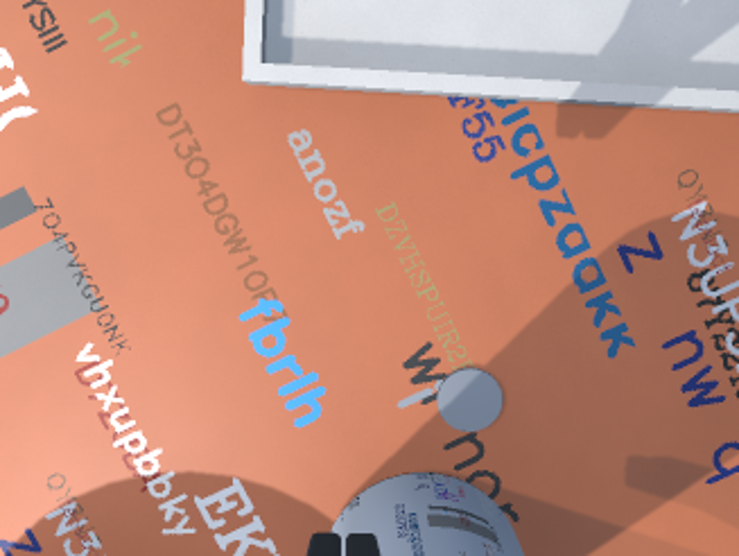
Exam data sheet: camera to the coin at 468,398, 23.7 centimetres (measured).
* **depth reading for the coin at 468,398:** 23.7 centimetres
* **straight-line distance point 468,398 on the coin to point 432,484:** 2.8 centimetres
